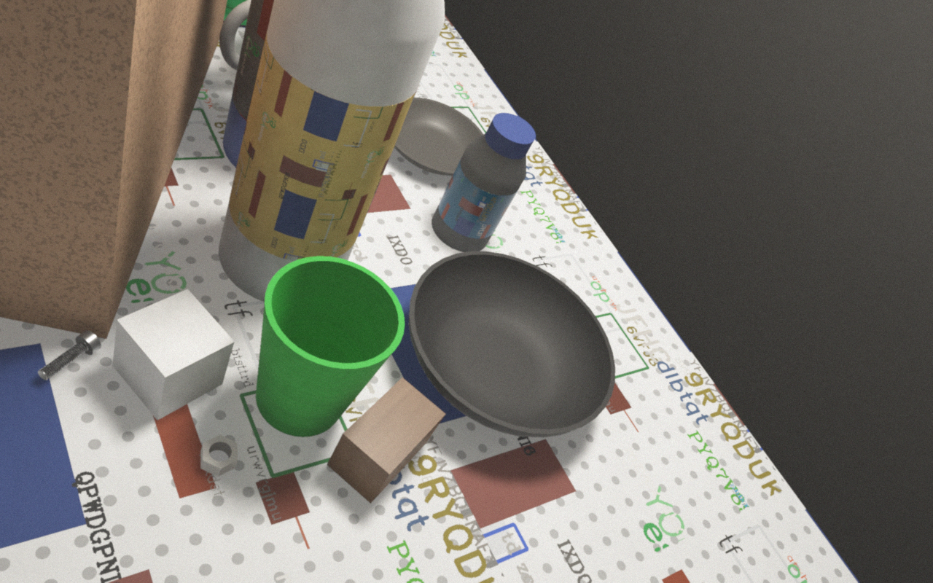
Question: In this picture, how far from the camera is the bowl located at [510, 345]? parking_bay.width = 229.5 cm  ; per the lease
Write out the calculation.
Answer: Real size ~ 13.3 cm
Endpoints: (426, 270), (593, 420)
Size in the image = sqrt((593 - 426)**2 + (420 - 270)**2) = 224 px
Focal length ~ 780 px
Depth = focal length * real size / size in the image = 780 * 13.3 / 224 = 46.3 cm
